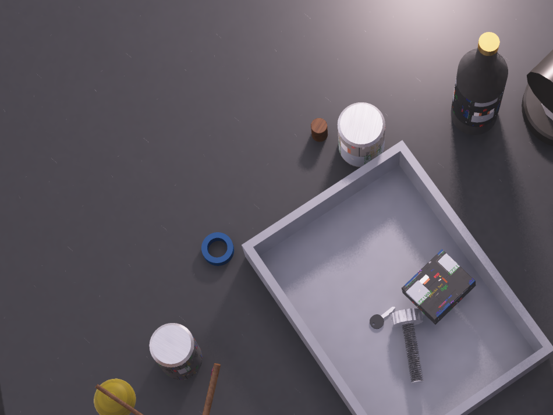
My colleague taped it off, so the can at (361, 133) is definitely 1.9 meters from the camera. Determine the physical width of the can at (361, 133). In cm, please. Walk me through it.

Distance = 190.0 cm (your figure)
Endpoints: (338, 135), (384, 135)
Size in pixels = 384 - 338 = 46 px
Focal length ≈ 1450 px
Actual size = distance * size in pixels / focal length = 190.0 * 46 / 1450 = 6.0 cm
